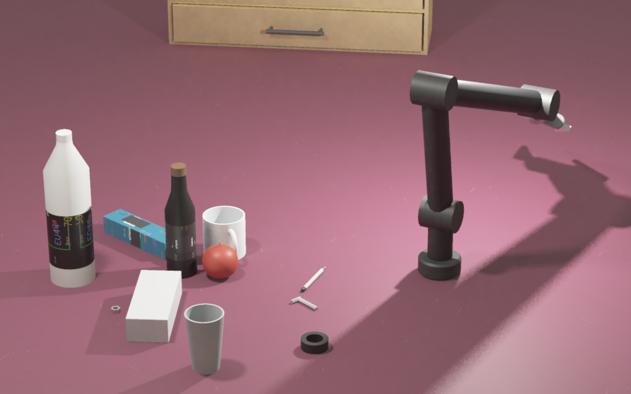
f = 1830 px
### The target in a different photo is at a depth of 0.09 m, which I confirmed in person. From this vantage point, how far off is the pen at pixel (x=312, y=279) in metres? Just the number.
3.59

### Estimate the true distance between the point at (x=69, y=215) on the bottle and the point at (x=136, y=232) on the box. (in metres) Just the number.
0.24

